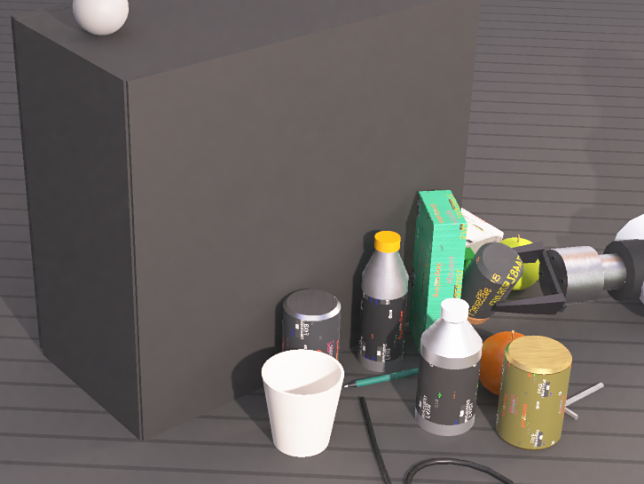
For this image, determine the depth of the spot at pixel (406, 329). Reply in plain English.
Estimated at 5.5 ft.
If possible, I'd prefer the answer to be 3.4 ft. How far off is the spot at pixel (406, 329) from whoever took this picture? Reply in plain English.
I'd estimate 5.5 ft.
